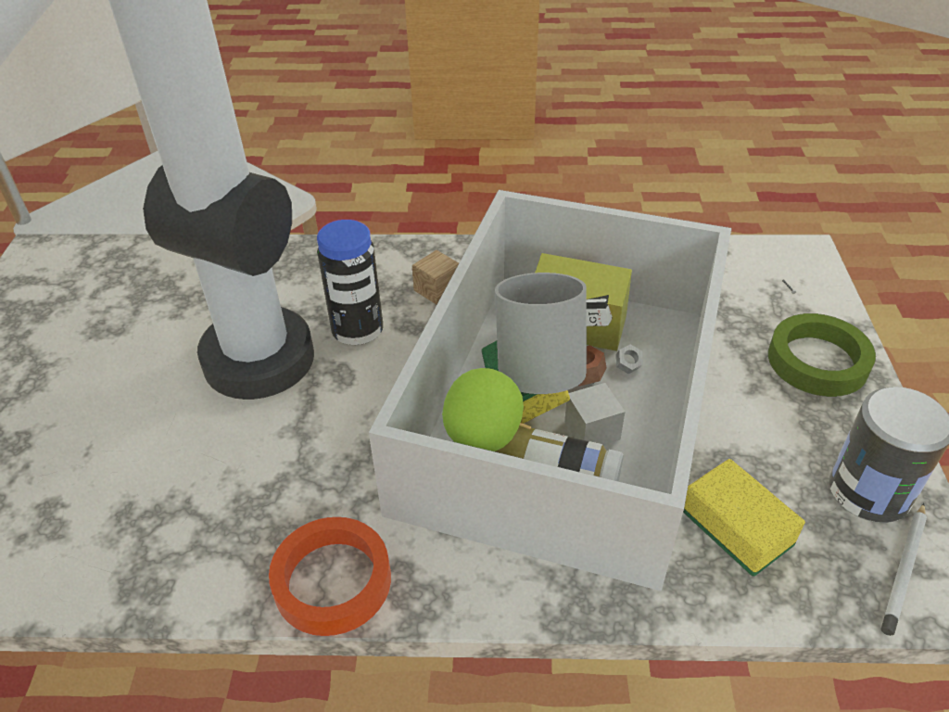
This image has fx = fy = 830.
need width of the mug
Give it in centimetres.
Close to 7.9 centimeters.
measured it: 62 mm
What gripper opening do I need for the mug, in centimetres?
The stated value is 6.2 centimeters.
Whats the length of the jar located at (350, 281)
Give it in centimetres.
11 centimeters end to end.
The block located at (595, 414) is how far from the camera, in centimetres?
It's 63.1 centimeters away.
